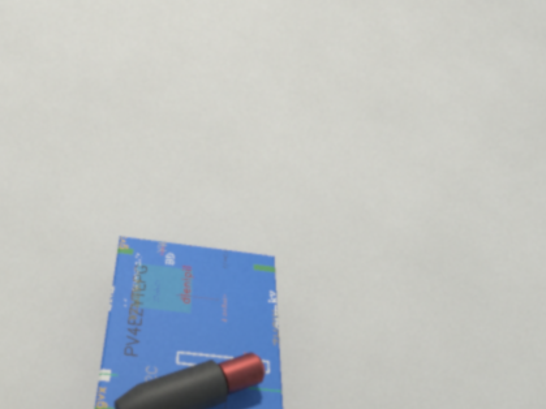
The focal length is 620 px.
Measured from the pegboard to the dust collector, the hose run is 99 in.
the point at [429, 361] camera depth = 9 in
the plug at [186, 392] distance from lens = 6 in
